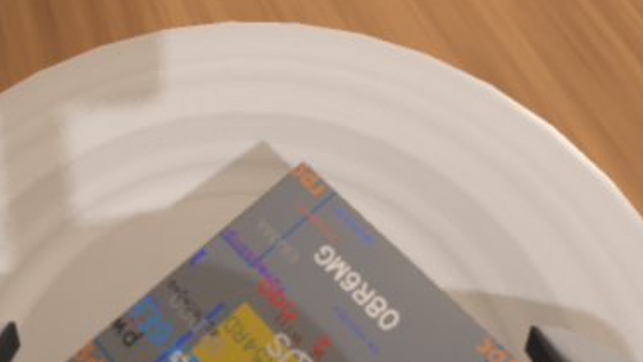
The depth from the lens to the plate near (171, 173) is 6 inches.
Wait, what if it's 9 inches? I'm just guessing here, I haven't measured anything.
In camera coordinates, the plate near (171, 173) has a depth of 6 inches.
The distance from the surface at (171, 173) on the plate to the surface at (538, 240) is 4 inches.
